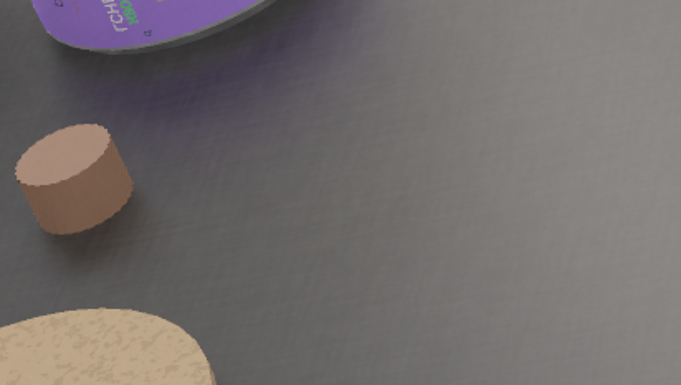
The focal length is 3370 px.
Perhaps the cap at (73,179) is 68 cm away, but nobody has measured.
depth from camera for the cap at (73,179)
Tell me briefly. Depth: 76.9 cm.
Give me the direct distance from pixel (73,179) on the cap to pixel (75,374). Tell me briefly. That's roughly 6.5 cm.
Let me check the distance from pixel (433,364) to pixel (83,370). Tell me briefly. Just about 8.3 cm.
